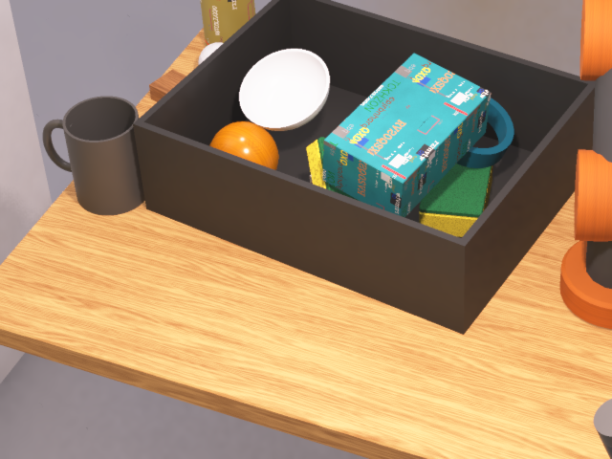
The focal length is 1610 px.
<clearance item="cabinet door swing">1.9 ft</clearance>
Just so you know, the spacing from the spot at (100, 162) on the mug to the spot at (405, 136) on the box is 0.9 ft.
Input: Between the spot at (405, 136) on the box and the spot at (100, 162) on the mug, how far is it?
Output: 0.9 ft.
